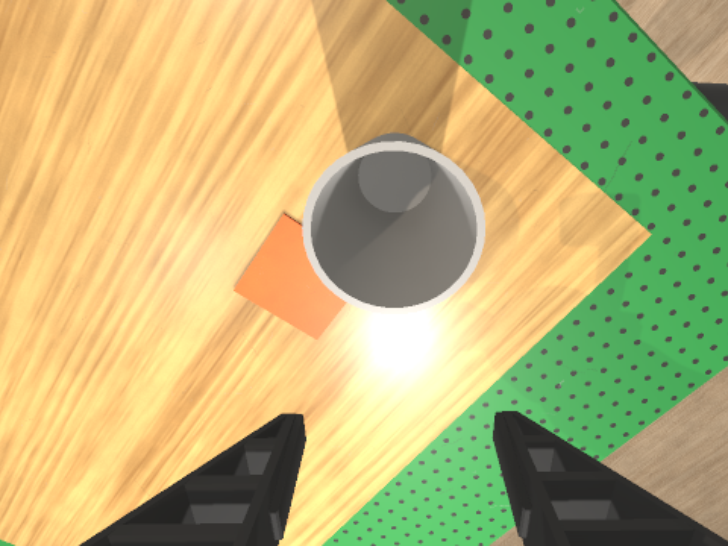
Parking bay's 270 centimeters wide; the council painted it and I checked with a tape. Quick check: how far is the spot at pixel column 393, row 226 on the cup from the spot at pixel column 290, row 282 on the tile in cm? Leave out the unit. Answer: 7.9
